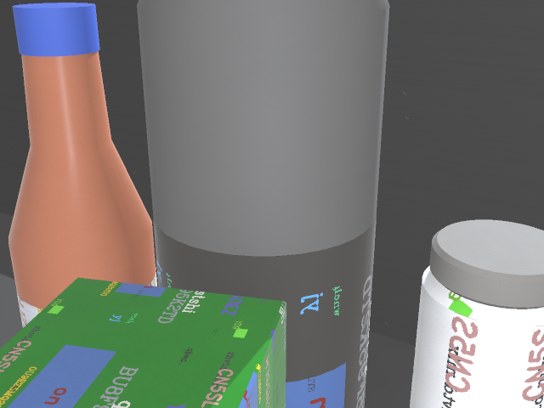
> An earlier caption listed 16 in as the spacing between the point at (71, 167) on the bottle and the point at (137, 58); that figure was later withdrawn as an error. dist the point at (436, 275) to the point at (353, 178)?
3 in
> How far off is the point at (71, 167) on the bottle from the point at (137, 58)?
23.1 in
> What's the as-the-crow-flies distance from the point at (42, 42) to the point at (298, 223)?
4.6 in
